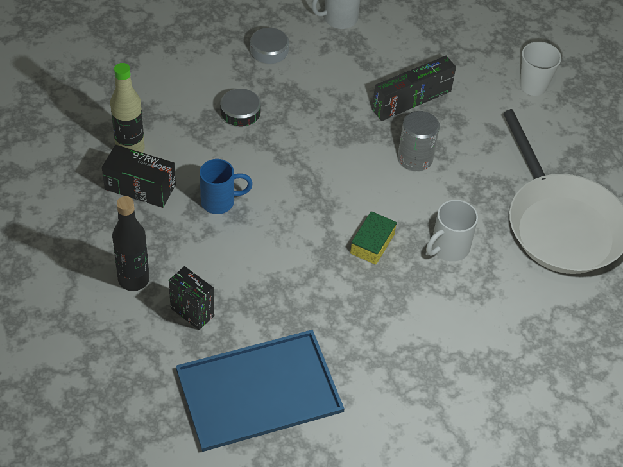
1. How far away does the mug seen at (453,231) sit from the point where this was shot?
2.4 meters.
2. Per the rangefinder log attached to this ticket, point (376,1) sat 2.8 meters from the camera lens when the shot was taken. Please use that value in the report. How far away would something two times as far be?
5.6 meters.
